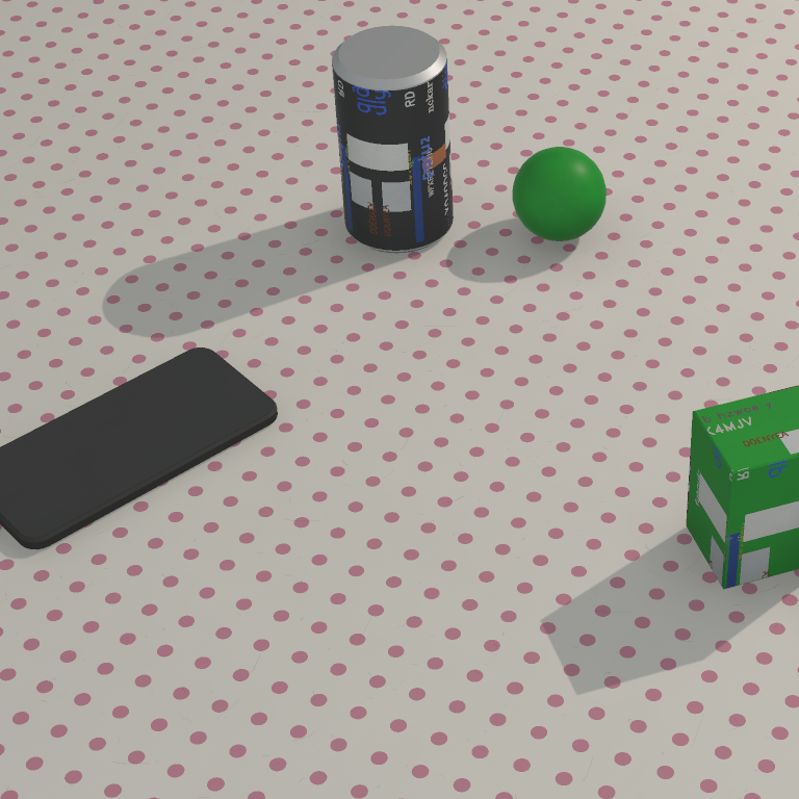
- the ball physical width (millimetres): 55
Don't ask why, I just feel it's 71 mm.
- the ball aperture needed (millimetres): 55
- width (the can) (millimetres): 65
